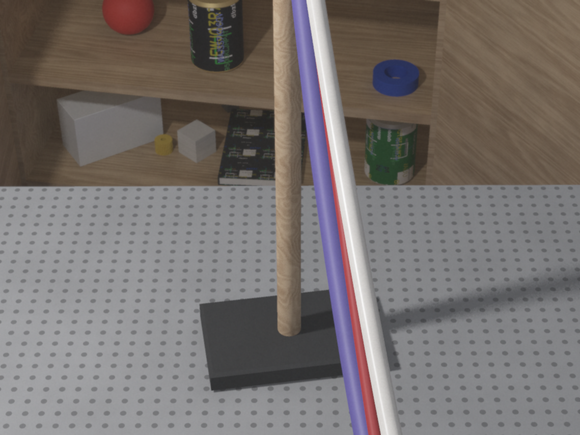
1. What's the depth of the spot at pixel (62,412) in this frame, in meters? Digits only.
0.782
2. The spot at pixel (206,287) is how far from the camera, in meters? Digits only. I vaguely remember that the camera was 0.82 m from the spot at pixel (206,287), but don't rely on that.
0.866
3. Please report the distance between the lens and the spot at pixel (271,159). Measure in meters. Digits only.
1.94
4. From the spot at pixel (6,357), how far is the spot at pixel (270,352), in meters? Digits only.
0.166
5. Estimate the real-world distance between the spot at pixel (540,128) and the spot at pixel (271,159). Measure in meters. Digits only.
0.528
